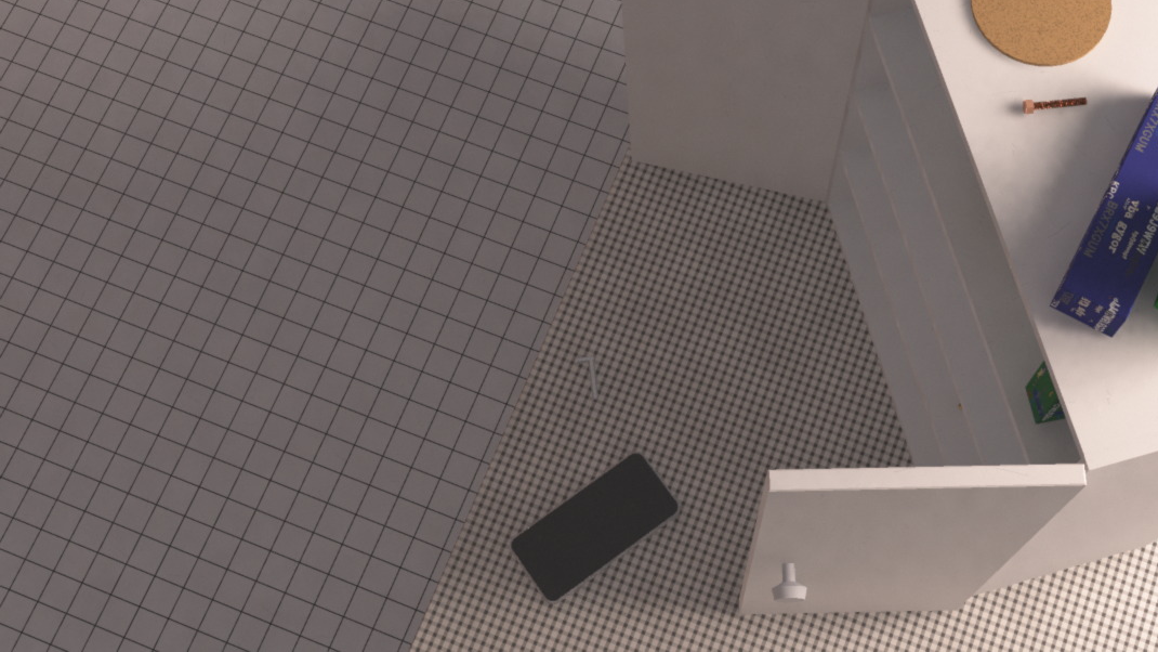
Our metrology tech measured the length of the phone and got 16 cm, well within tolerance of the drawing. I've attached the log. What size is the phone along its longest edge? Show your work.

True size = 16.0 cm (your figure)
No estimate is needed, so the answer is 16.0 cm.
